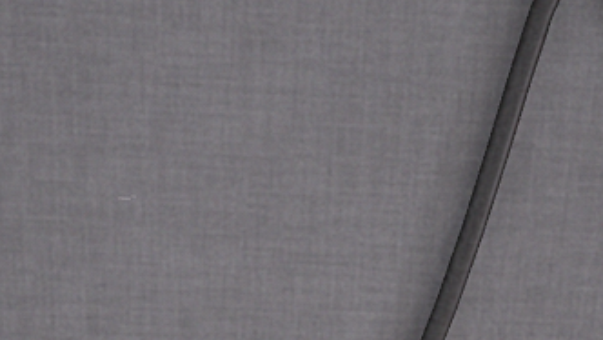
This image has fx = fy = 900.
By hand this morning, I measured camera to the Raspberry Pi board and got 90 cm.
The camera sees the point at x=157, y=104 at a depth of 23.8 cm.
